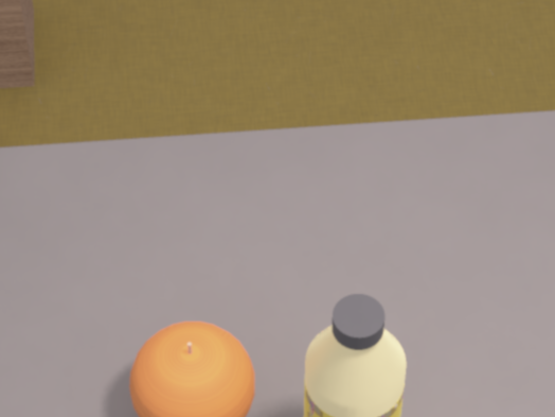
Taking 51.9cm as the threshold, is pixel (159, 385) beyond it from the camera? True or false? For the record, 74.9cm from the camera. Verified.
True.
